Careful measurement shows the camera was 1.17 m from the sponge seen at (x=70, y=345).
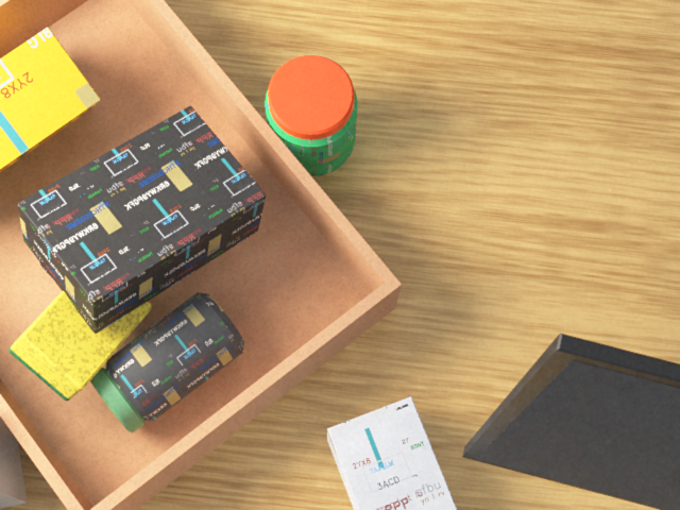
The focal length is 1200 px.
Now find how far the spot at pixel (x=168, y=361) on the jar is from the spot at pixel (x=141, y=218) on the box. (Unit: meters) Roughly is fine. I get 0.15 m.
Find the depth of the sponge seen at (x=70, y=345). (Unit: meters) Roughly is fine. 1.17 m, going by the figure you gave.
